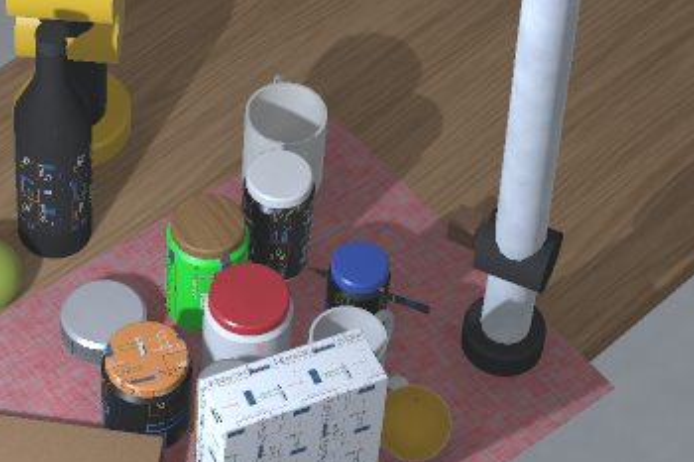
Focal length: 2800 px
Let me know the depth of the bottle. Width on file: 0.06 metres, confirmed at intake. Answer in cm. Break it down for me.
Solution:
Actual span = 6.0 cm (as stated)
Edges: (14, 141), (90, 139)
Span in the image = sqrt((90 - 14)**2 + (141 - 139)**2) = 76 px
Distance = focal length * actual span / span in the image = 2800 * 6.0 / 76 = 221.1 cm
